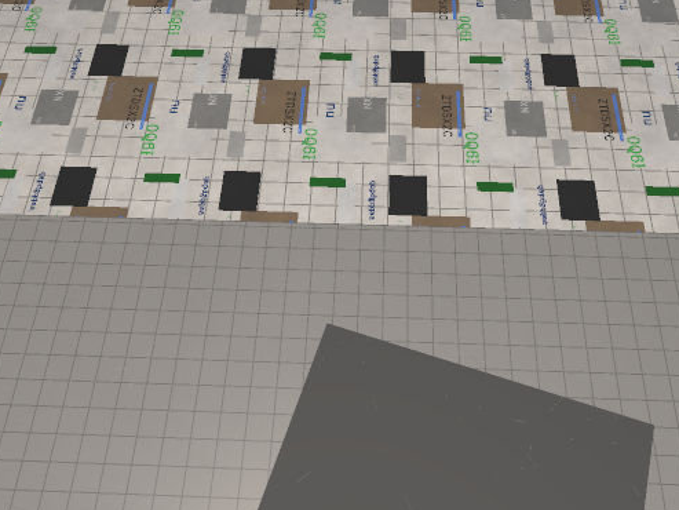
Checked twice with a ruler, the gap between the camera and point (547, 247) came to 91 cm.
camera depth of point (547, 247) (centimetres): 91
